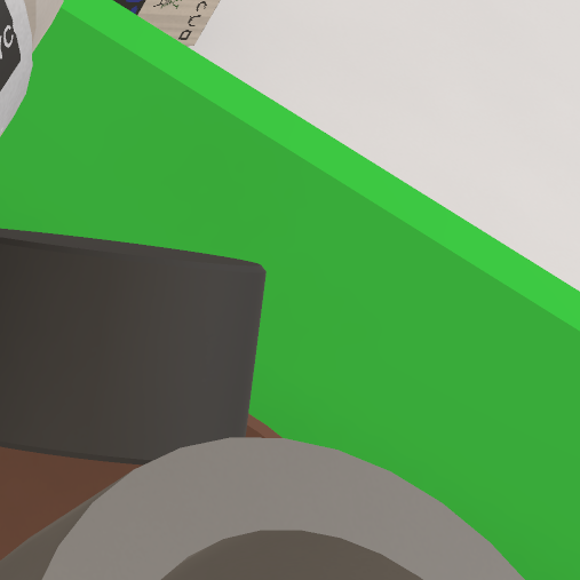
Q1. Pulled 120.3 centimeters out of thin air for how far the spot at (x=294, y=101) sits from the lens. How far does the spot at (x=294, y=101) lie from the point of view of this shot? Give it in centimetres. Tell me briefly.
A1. Around 78.3 cm.

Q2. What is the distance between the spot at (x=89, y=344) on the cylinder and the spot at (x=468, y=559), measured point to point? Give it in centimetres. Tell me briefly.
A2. About 7.2 cm apart.

